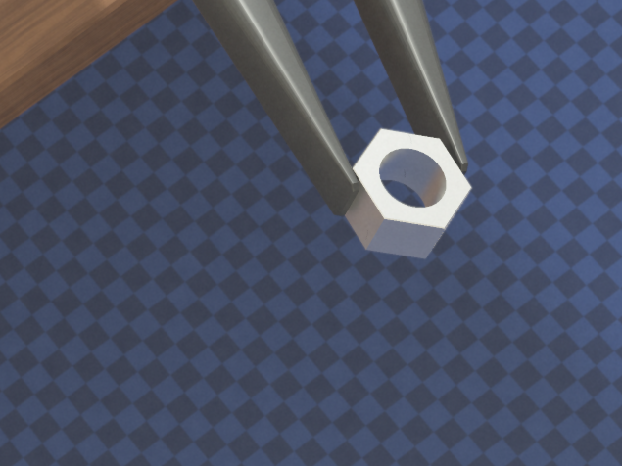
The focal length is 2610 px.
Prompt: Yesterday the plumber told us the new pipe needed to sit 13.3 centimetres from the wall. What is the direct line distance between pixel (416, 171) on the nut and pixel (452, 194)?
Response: 1.7 centimetres

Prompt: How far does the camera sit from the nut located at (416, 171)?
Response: 77.5 centimetres

